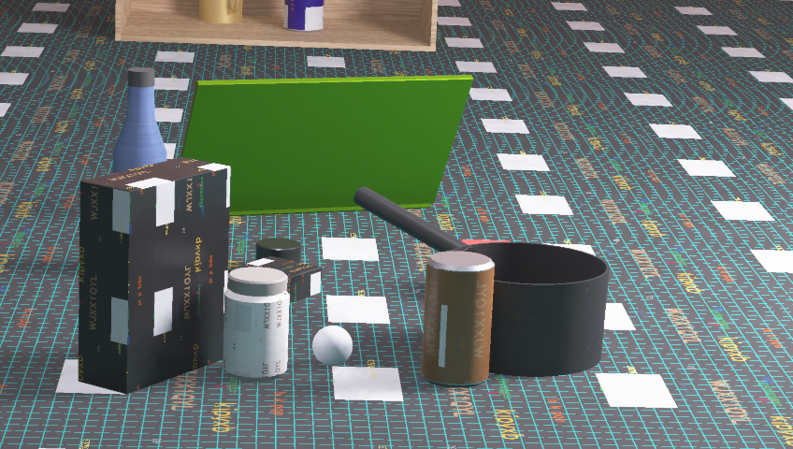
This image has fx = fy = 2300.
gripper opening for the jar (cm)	6
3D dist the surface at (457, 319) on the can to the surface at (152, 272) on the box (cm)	29
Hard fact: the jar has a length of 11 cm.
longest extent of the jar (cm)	11
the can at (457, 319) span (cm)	13
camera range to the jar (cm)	222
